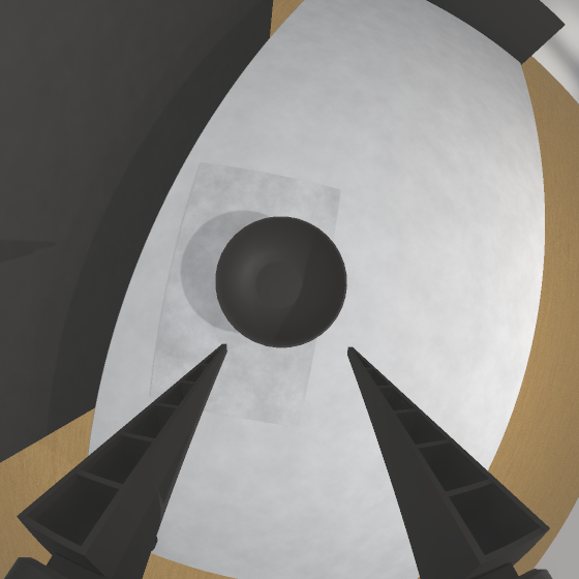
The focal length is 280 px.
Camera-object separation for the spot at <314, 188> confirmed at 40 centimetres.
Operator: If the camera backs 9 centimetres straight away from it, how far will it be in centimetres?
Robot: That comes to 49 centimetres.
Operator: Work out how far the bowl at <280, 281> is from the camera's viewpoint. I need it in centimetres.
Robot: 38 centimetres.
